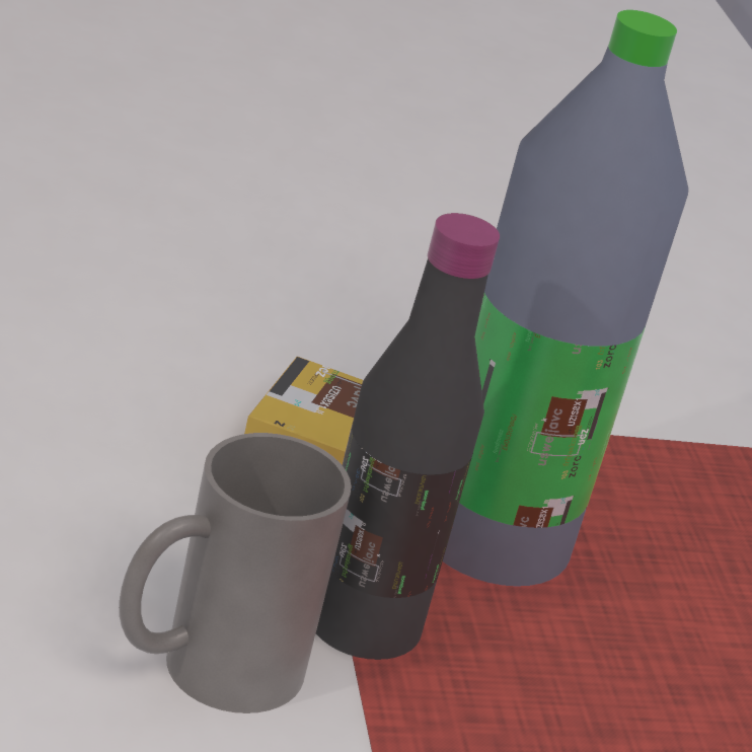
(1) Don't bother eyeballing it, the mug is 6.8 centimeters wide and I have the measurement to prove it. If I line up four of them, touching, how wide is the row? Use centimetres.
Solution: 27.2 centimeters
